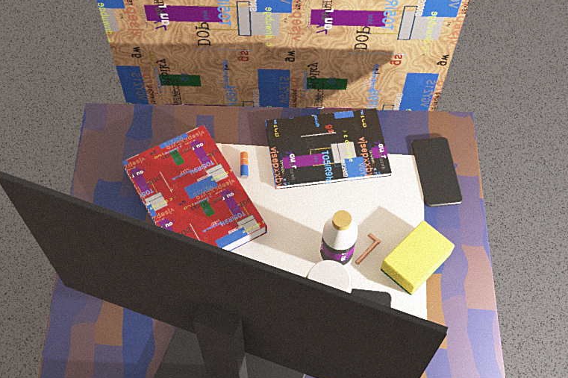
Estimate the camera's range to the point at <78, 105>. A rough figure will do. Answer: Around 232 centimetres.
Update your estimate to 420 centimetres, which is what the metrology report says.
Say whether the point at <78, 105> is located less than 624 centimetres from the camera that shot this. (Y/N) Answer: Y.
